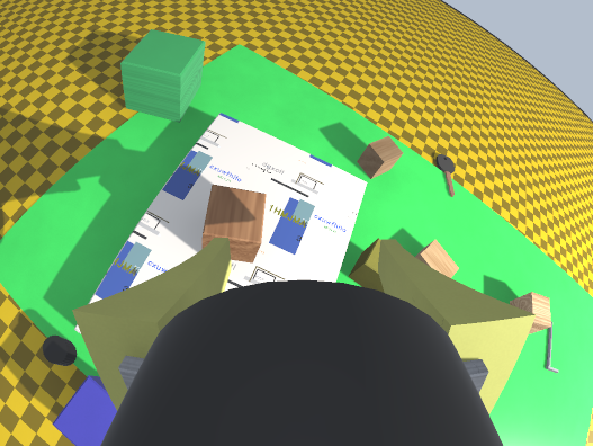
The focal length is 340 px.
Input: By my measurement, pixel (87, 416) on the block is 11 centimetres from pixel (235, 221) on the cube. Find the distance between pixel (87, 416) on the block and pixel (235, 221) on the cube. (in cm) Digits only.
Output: 11
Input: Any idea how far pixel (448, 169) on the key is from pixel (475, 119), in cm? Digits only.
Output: 12
